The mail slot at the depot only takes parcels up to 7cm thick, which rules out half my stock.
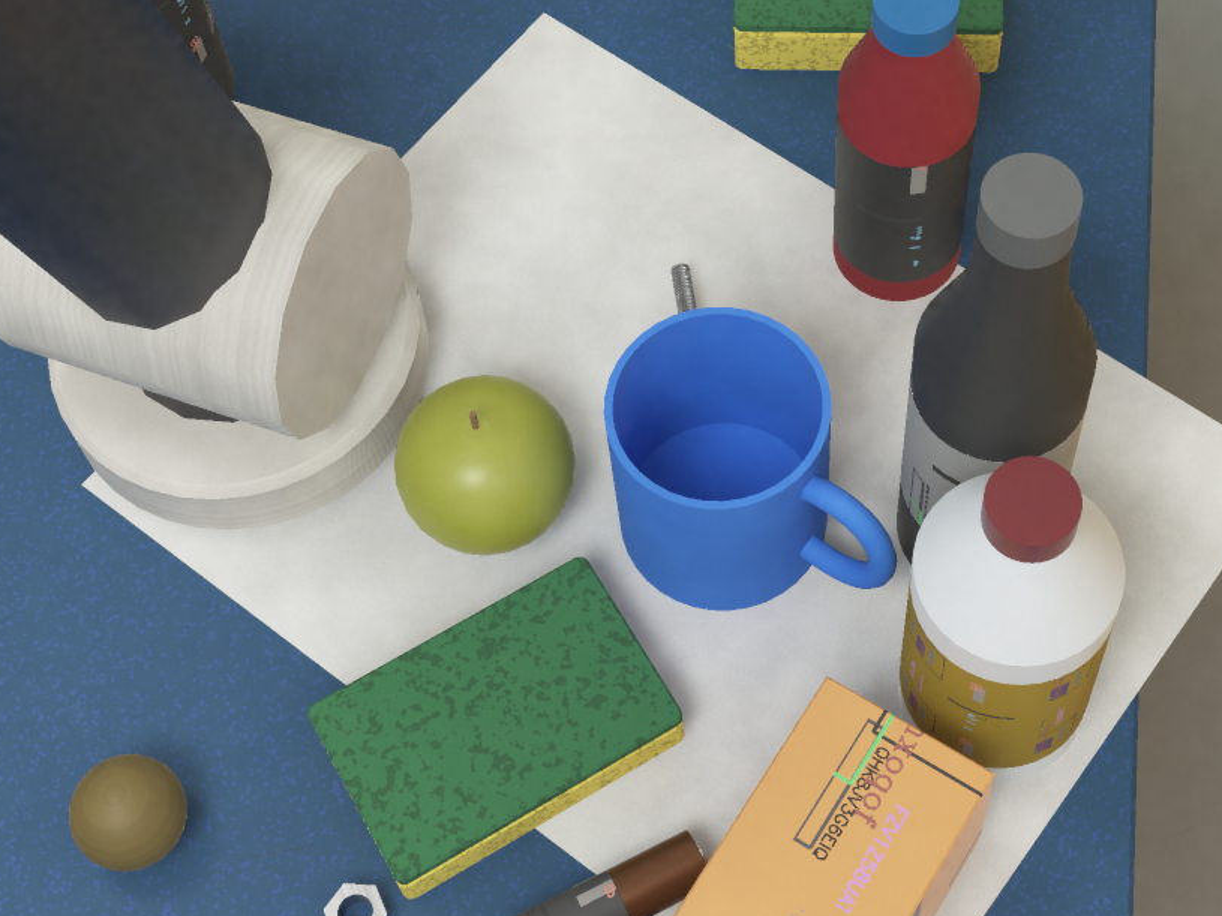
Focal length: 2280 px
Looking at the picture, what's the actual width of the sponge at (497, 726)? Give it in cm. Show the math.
Distance ≈ 80.8 cm
Edges: (445, 632), (551, 818)
Size in pixels = sqrt((551 - 445)^2 + (818 - 632)^2) = 214 px
Real size = distance * size in pixels / focal length = 80.8 * 214 / 2280 = 7.6 cm
